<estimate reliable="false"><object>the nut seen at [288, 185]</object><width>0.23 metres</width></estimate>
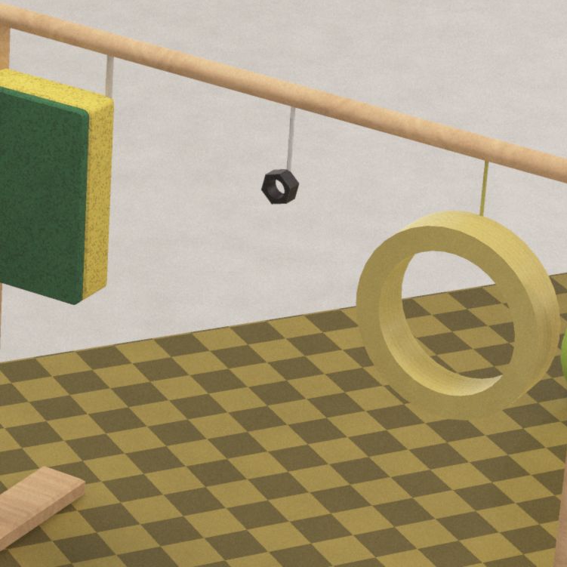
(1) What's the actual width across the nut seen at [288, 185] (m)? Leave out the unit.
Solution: 0.02
